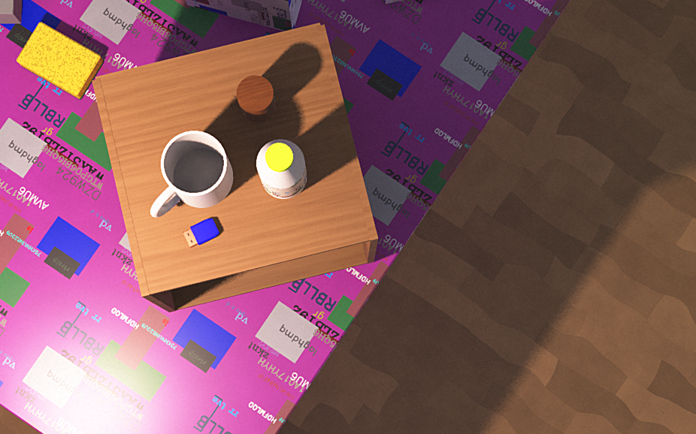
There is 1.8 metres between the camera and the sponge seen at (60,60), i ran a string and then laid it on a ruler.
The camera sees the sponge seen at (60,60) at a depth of 1.8 metres.
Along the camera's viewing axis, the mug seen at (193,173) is 1.6 metres out.
